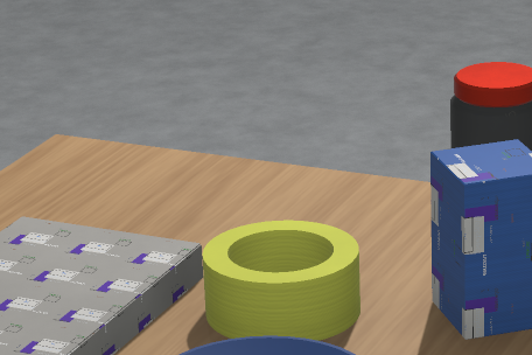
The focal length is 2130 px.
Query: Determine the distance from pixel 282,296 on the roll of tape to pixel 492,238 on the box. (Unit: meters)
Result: approximately 0.15 meters
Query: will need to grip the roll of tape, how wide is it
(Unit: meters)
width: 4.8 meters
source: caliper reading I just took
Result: 4.8 meters can't be right. It looks like about 0.11 meters.
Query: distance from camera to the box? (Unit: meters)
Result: approximately 1.46 meters
